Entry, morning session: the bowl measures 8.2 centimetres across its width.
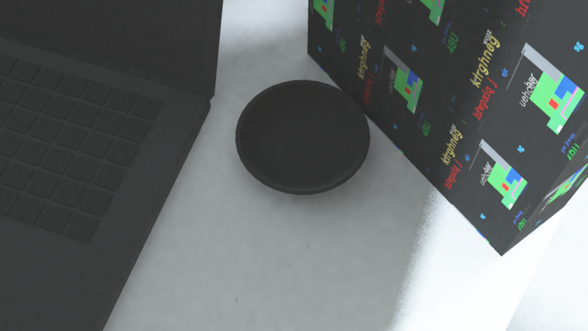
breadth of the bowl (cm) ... 8.2
